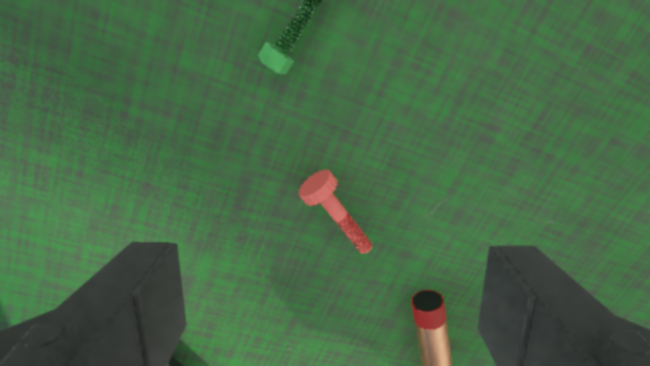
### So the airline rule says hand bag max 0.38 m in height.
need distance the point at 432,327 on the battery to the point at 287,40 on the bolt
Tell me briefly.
It comes to 0.135 m.

